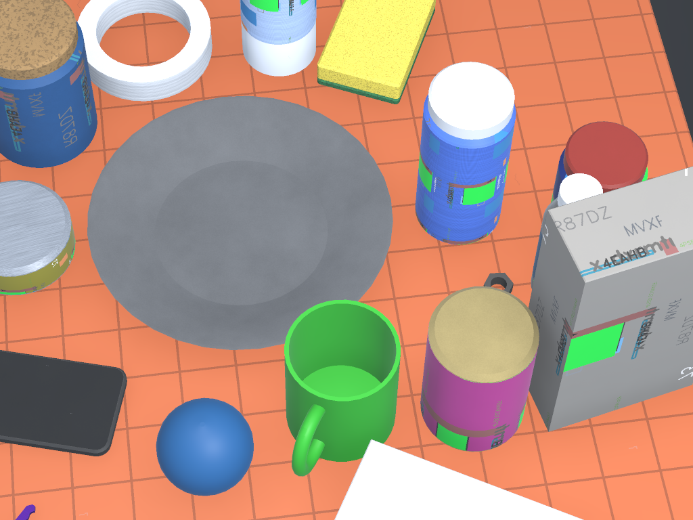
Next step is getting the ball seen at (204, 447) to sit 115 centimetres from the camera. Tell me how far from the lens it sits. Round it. Around 118 centimetres.
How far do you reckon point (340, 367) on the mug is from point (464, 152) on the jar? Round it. About 18 centimetres apart.
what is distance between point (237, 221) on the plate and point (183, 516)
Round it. ~24 centimetres
